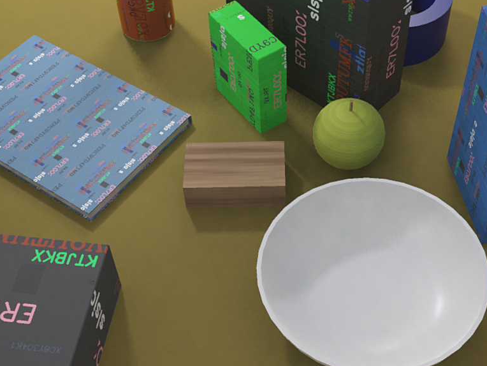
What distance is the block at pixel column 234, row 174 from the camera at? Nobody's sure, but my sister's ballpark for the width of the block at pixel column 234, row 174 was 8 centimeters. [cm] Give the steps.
Physical size: about 5.4 cm
Edges: (233, 142), (234, 206)
Apparent size = sqrt((234 - 233)^2 + (206 - 142)^2) = 64 px
Focal length: about 800 px
Depth = focal length * physical size / apparent size = 800 * 5.4 / 64 = 67.5 cm
